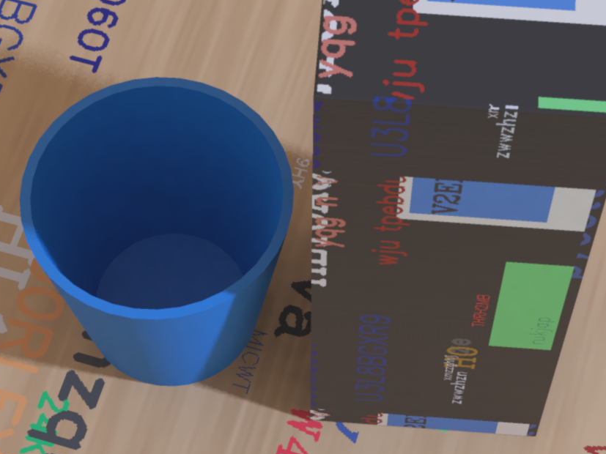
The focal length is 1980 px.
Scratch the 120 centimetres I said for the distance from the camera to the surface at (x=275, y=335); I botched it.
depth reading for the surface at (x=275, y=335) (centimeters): 62
